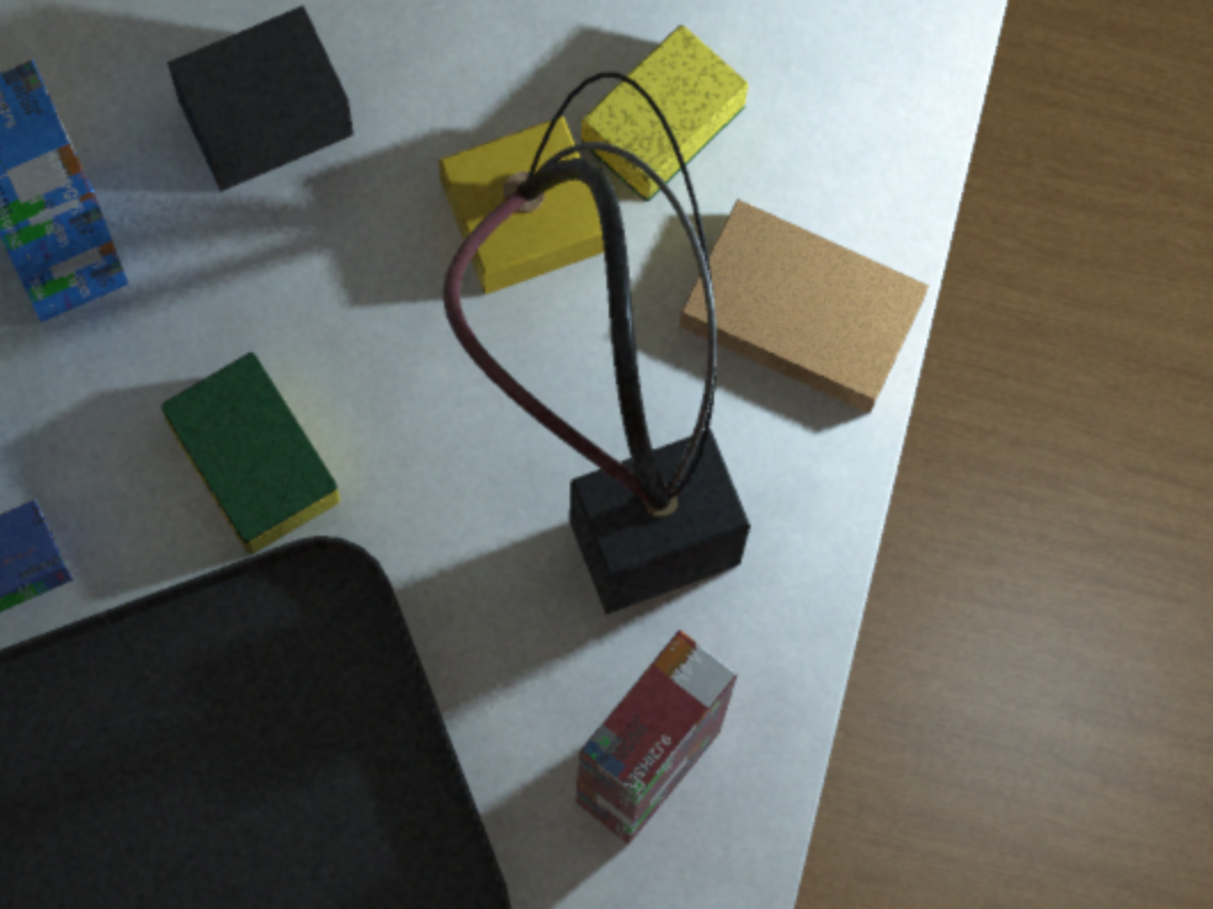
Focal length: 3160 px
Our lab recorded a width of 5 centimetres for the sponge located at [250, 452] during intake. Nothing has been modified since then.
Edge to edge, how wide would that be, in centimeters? 5 centimetres wide.
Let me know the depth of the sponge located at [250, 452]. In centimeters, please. The depth is 147 centimetres.
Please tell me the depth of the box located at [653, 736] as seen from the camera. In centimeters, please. 133 centimetres.
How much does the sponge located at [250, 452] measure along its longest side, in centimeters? 8 centimetres.
